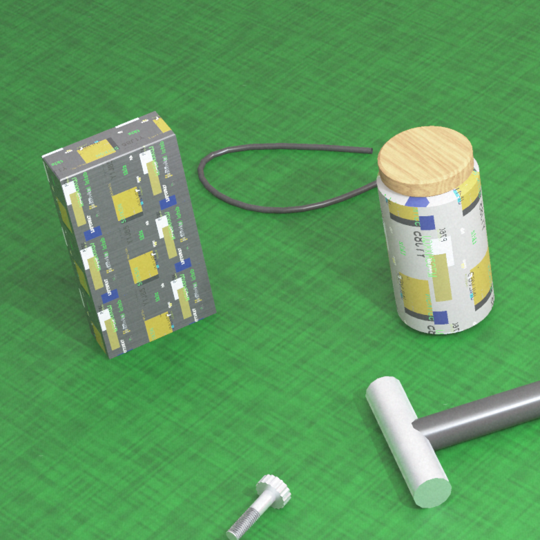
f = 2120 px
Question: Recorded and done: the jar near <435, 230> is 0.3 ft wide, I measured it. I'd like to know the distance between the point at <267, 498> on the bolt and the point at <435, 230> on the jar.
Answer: 0.9 ft.

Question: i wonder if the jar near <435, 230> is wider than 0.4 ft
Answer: No.

